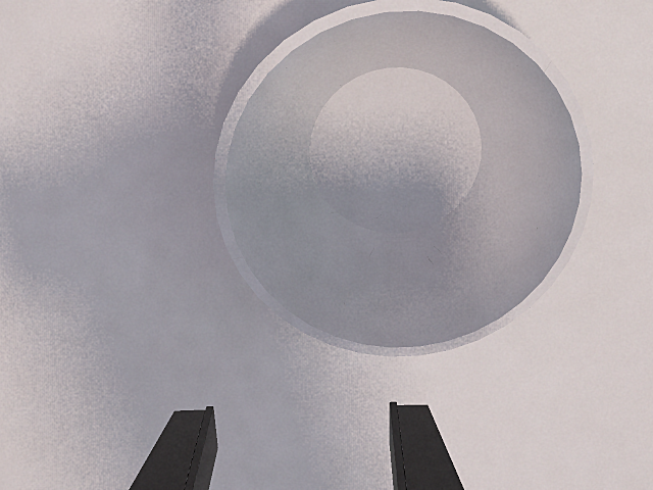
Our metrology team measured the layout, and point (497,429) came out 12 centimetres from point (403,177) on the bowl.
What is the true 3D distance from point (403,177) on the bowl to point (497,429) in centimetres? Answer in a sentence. The segment joining point (403,177) on the bowl and point (497,429) has a length of 12 centimetres.
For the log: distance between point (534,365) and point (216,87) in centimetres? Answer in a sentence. The straight-line distance between point (534,365) and point (216,87) is 16.3 centimetres.
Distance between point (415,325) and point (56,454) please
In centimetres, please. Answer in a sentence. From point (415,325) to point (56,454) it is 17 centimetres.
